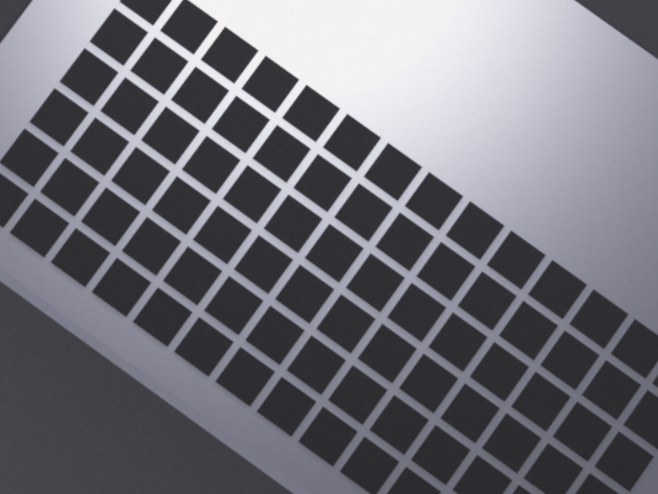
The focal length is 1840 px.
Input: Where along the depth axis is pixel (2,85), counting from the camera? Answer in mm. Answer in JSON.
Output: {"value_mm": 692}
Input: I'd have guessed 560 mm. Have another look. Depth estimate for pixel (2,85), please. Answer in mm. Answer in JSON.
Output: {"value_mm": 692}
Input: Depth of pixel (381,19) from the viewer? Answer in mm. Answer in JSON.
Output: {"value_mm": 700}
